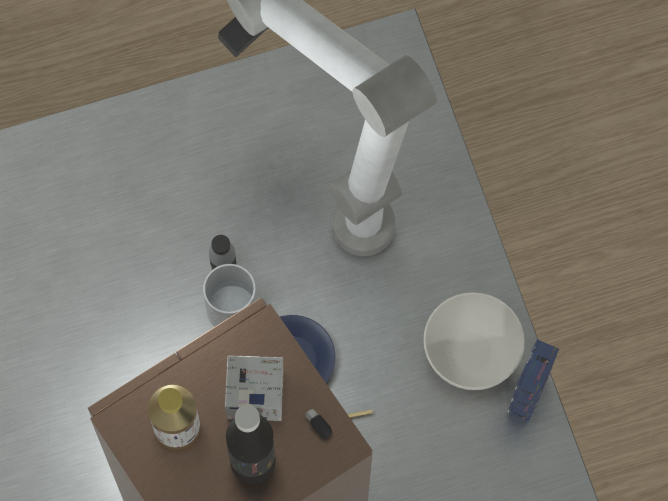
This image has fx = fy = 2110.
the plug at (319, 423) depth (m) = 2.79
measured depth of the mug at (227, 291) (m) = 3.5
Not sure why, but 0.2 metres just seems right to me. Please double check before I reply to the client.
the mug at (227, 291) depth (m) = 3.5
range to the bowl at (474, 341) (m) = 3.47
